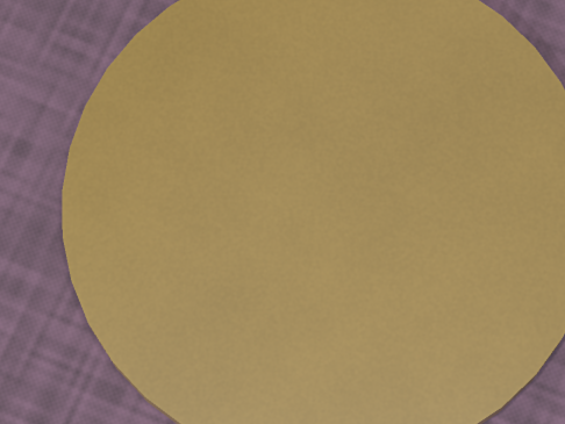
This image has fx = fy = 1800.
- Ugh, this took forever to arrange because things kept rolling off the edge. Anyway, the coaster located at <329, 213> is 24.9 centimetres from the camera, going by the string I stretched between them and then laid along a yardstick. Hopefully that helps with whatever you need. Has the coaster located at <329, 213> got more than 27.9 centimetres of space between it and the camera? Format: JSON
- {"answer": false}
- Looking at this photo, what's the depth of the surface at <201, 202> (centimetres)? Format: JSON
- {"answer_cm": 25}
